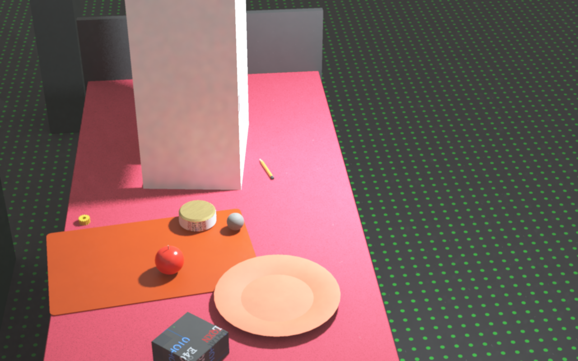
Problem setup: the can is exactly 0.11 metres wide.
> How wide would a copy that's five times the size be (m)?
0.55 metres.
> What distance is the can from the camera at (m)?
About 2.9 metres.
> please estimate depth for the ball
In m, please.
About 2.88 metres.
